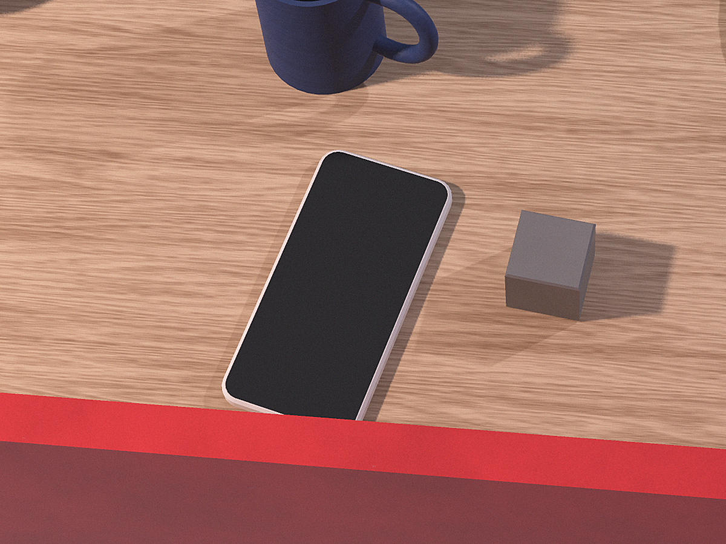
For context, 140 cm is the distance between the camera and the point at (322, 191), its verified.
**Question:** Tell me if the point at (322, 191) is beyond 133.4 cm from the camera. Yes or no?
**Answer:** Yes.

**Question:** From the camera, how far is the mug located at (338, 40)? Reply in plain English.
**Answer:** The depth is 138.7 cm.

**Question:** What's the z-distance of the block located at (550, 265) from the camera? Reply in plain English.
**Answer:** The camera is 132.9 cm from the block located at (550, 265).

